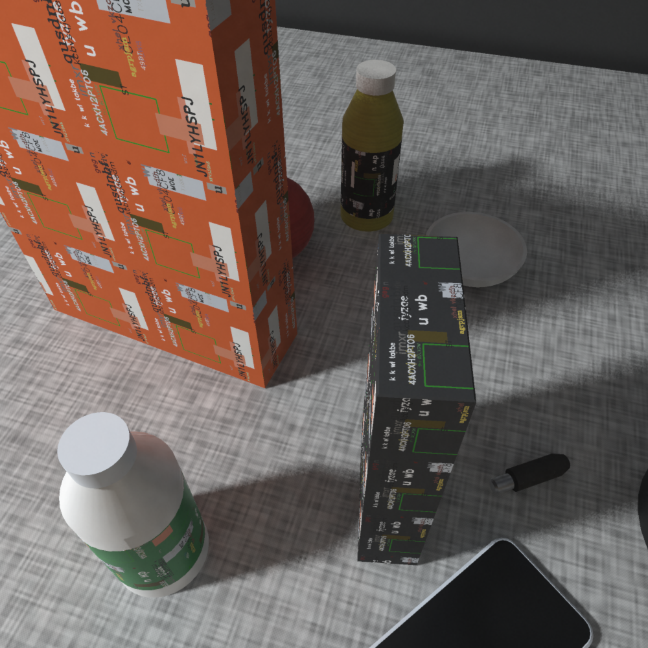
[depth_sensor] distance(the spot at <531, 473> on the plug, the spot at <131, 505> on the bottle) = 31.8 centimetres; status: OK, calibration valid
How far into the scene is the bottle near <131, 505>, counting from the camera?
34.3 centimetres
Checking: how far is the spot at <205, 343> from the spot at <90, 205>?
15.8 centimetres
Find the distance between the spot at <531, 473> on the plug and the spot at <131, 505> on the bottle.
31.8 centimetres
